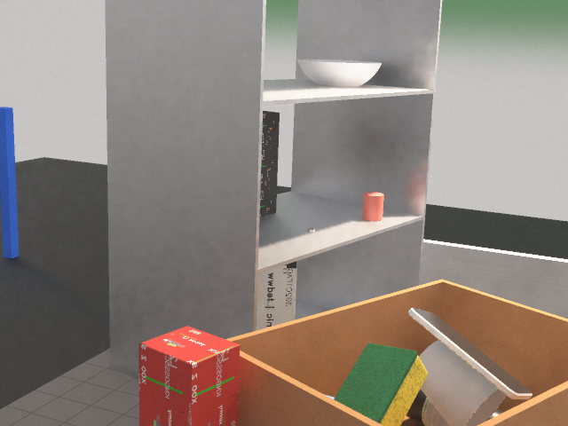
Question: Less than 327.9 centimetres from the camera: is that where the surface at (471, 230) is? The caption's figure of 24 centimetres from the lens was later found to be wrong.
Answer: No

